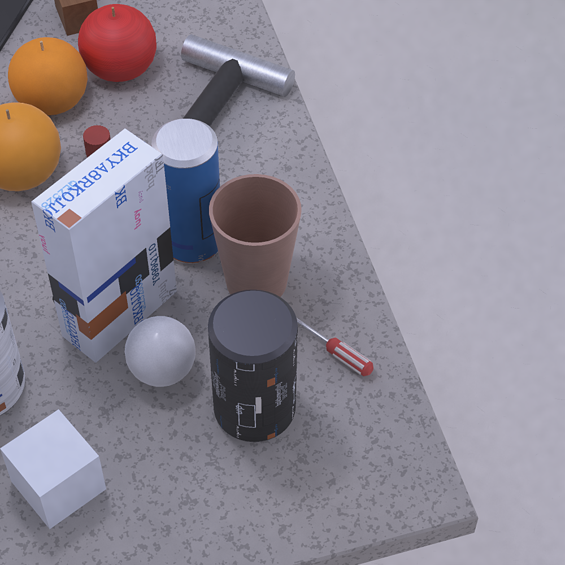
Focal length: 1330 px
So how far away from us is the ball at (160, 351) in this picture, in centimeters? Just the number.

104.4

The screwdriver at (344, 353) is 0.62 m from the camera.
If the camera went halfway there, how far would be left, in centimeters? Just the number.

31

